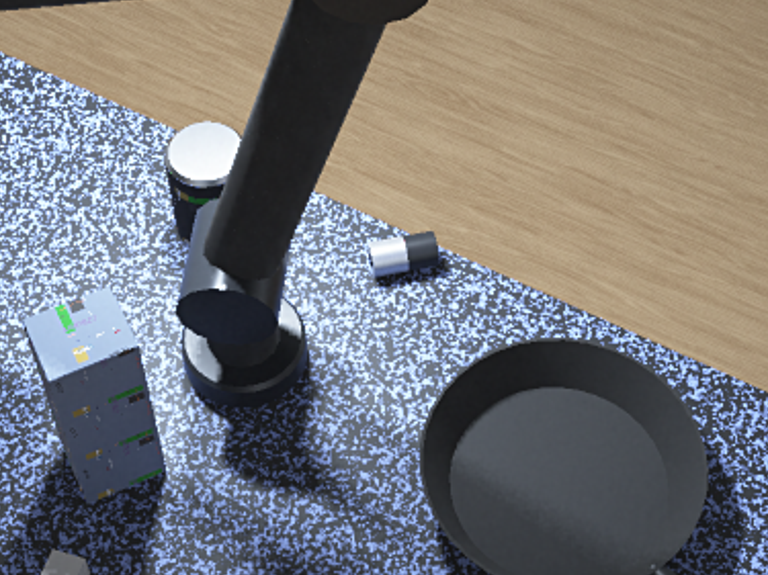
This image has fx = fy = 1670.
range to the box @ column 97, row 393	1.28 meters
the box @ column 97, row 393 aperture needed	0.07 meters
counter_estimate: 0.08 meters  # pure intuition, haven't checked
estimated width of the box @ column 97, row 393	0.07 meters
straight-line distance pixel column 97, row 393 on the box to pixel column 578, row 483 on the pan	0.42 meters
